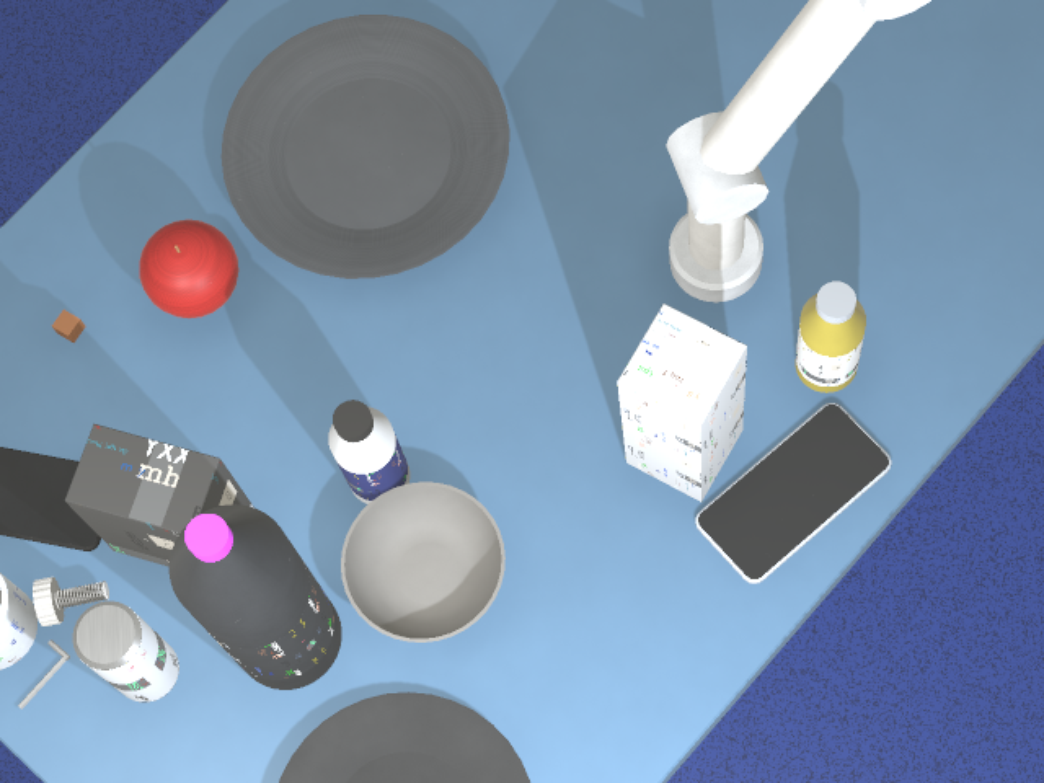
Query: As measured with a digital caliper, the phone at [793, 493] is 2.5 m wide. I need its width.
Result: That 2.5 m doesn't fit this picture. I'd estimate 0.07 m.
